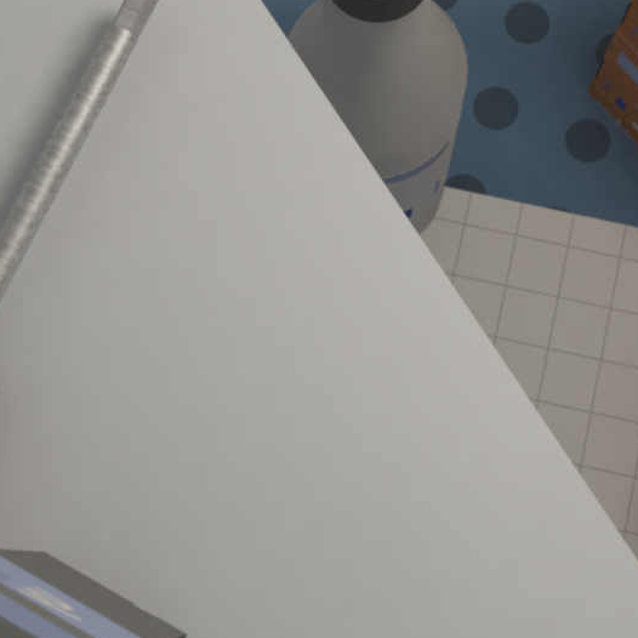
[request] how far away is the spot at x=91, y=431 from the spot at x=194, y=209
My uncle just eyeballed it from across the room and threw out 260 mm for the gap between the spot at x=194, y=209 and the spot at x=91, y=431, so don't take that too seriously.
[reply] 44 mm
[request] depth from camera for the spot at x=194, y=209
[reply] 260 mm
